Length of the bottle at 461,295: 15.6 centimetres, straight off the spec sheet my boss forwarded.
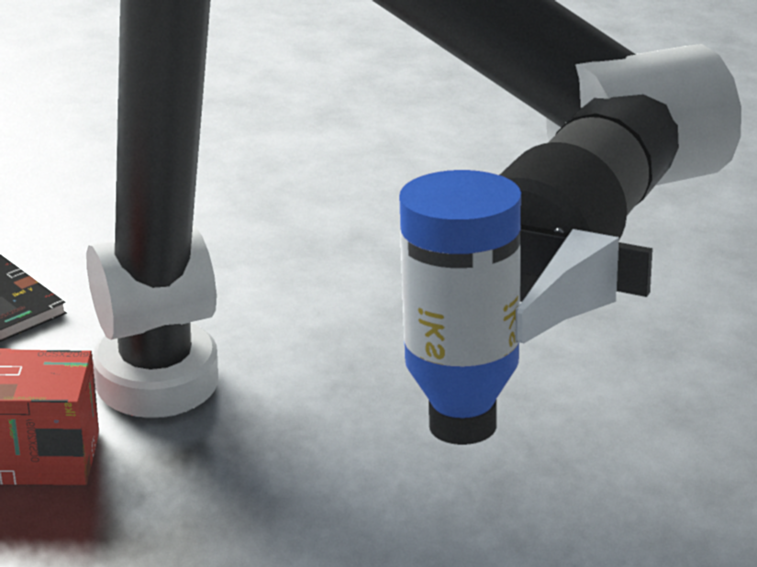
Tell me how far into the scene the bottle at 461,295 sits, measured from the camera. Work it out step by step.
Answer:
Actual size ~ 15.6 cm (from the question)
Endpoints: (459, 170), (459, 444)
Size in the image = 444 - 170 = 274 px
Focal length ~ 1440 px
Distance = focal length * actual size / size in the image = 1440 * 15.6 / 274 = 82.0 cm
